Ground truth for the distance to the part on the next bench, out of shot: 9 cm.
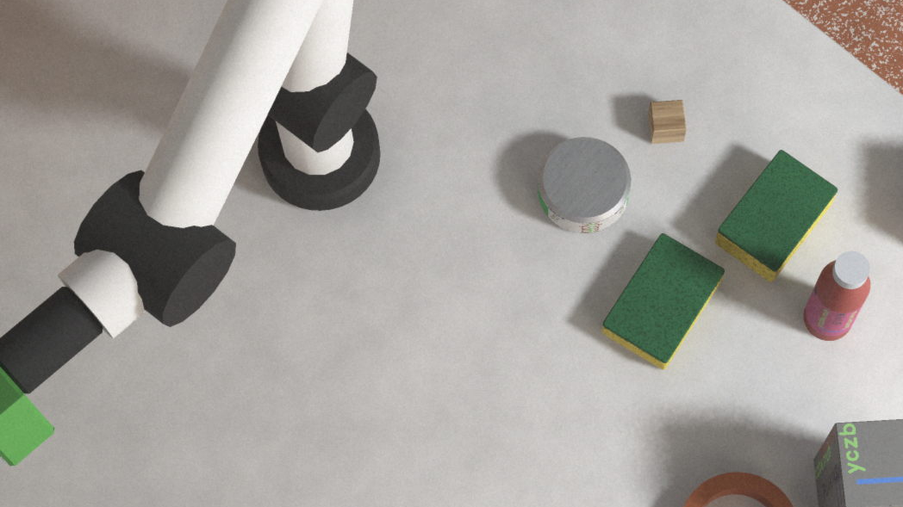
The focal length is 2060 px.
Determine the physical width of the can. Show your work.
Depth: about 188.4 cm
Endpoints: (538, 185), (630, 185)
Apparent size = 630 - 538 = 92 px
Actual size = depth * apparent size / focal length = 188.4 * 92 / 2060 = 8.4 cm
